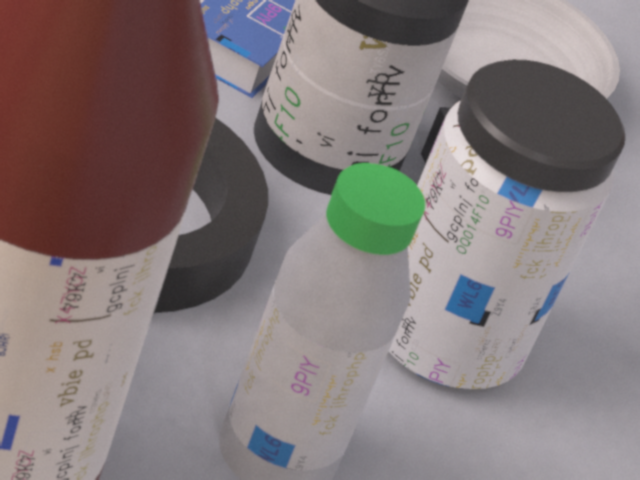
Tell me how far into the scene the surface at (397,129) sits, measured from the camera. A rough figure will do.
Approximately 83 cm.
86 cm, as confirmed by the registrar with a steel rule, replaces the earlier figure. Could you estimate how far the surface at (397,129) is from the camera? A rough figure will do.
86 cm.
